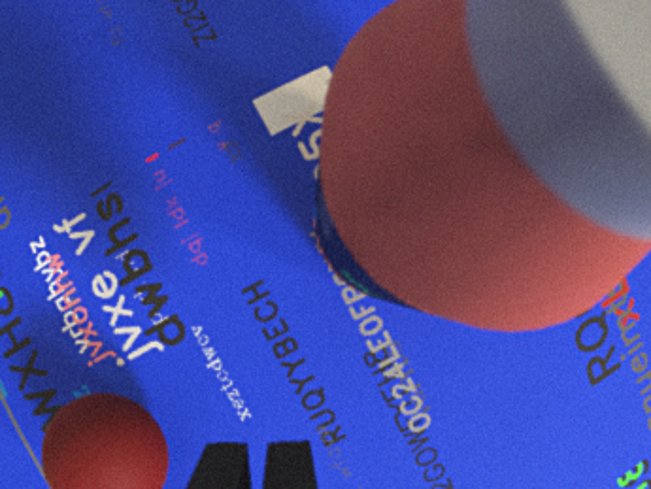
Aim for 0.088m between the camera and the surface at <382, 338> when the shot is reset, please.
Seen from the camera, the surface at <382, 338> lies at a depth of 0.15m.
